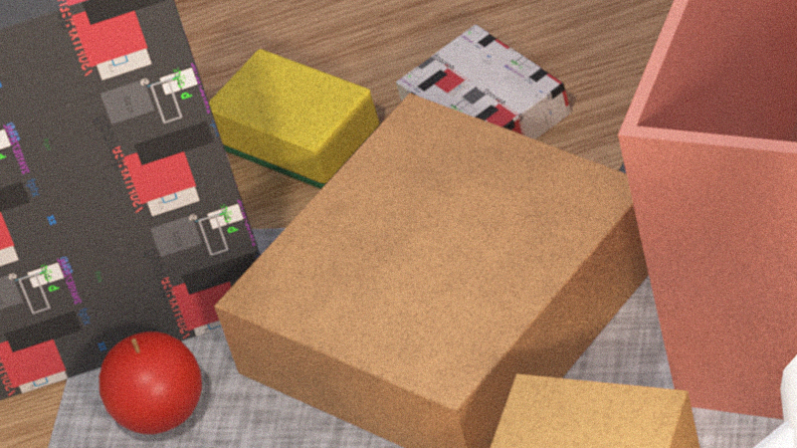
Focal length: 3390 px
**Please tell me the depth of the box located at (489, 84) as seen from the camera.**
Approximately 2.12 m.

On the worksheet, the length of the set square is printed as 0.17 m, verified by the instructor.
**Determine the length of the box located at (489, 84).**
Approximately 0.1 m.

